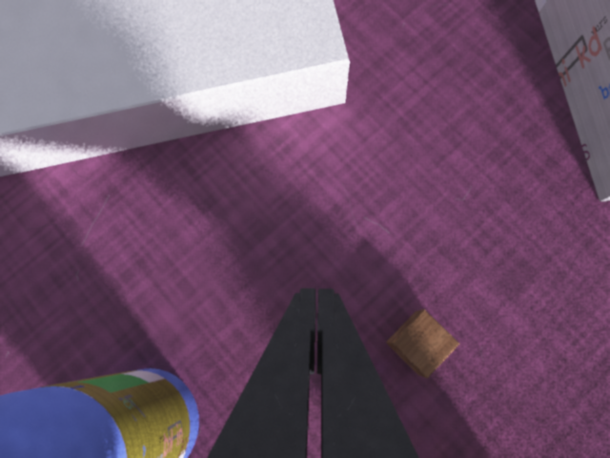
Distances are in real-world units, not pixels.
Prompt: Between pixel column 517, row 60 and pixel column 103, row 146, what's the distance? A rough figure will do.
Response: Measured in 3D, the distance from pixel column 517, row 60 to pixel column 103, row 146 is 21 cm.

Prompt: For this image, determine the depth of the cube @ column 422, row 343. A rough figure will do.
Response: Measured from the camera, the cube @ column 422, row 343 is 20 cm away.

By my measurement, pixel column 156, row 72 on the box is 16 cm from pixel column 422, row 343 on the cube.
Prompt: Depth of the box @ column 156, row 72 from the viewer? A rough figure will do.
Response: In camera coordinates, the box @ column 156, row 72 has a depth of 21 cm.

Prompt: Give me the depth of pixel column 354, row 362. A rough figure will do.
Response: The depth of pixel column 354, row 362 is 15 cm.

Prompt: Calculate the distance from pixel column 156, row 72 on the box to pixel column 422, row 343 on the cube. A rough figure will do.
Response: Measured in 3D, the distance from pixel column 156, row 72 on the box to pixel column 422, row 343 on the cube is 16 cm.

